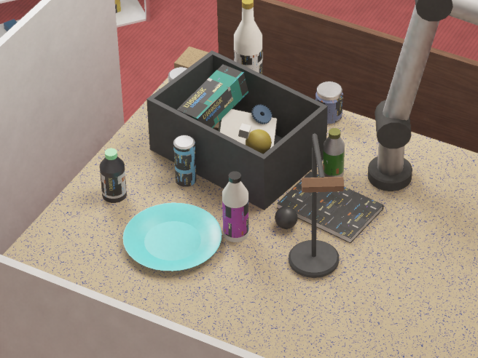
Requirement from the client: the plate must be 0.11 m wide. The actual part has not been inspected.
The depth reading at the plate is 3.94 m.
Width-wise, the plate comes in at 0.24 m.
